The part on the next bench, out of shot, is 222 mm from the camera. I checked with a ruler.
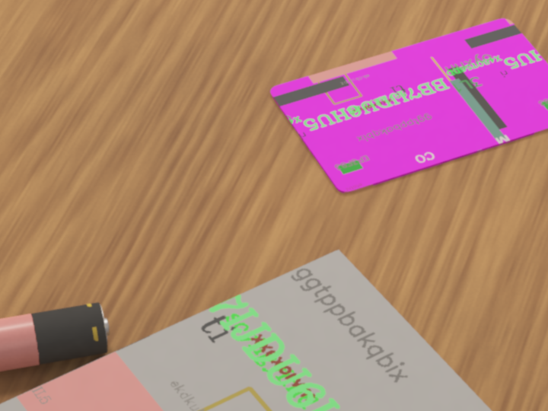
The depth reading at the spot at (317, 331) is 614 mm.
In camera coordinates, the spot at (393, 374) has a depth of 602 mm.
